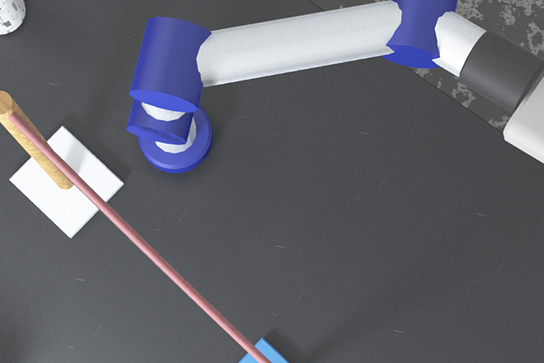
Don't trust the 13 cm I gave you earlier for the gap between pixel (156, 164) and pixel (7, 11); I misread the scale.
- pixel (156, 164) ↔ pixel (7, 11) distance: 27 cm
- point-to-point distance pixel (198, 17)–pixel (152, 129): 29 cm
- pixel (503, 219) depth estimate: 170 cm
